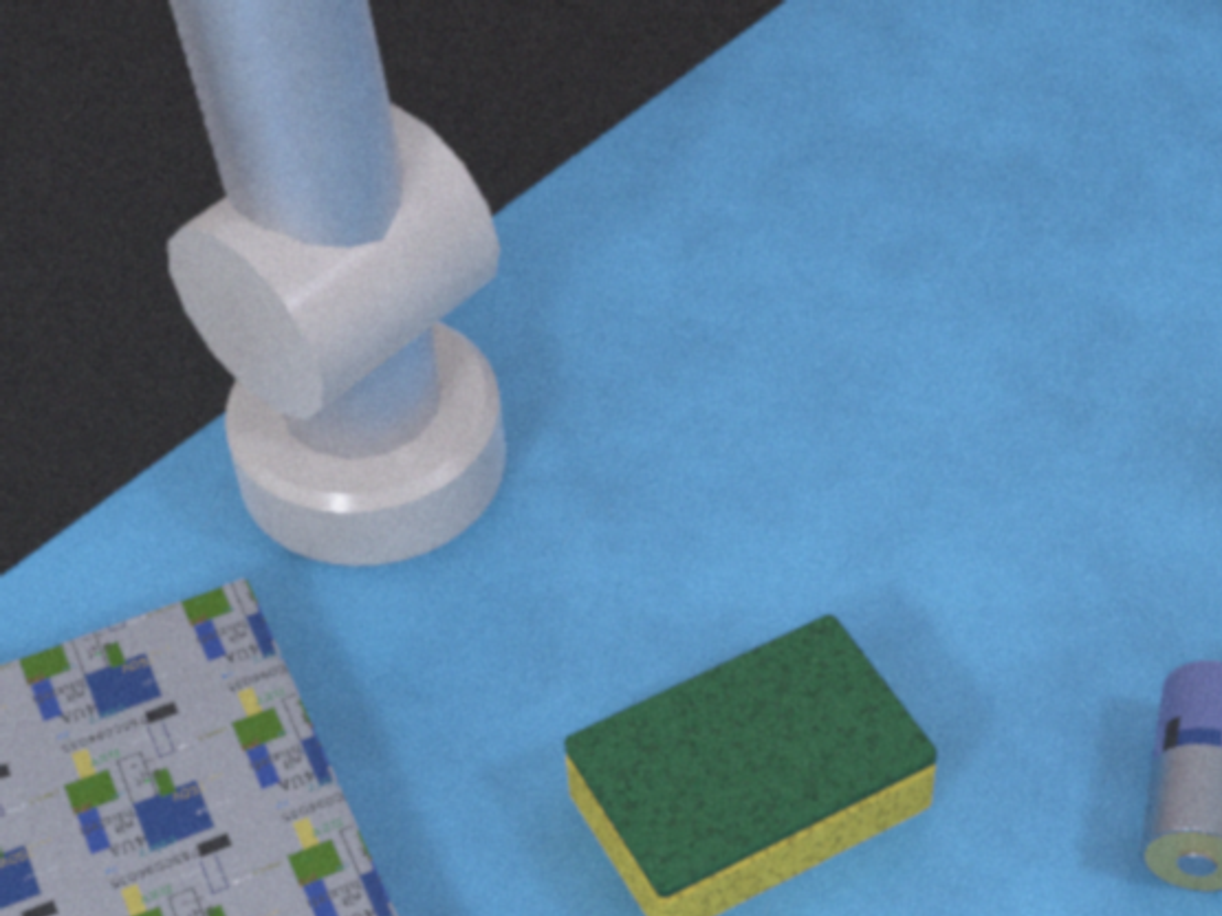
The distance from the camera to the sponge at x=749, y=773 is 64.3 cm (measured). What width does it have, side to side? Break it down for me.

Depth = 64.3 cm (given)
Opposite edges: (703, 672), (803, 870)
Span in pixels = sqrt((803 - 703)^2 + (870 - 672)^2) = 222 px
Focal length: about 2400 px
Actual span = depth * span in pixels / focal length = 64.3 * 222 / 2400 = 5.9 cm
